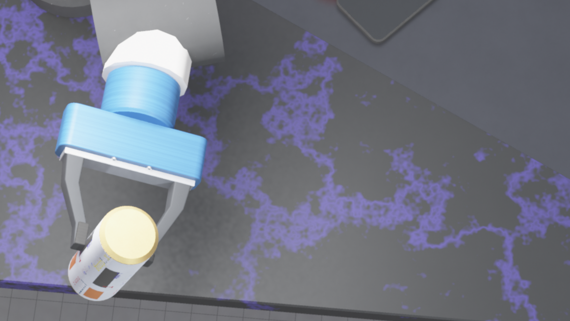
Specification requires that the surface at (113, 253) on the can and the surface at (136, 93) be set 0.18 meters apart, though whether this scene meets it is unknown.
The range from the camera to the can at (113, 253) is 1.25 meters.
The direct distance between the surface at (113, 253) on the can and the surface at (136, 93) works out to 0.17 meters.
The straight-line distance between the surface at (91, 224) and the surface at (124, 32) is 0.29 meters.
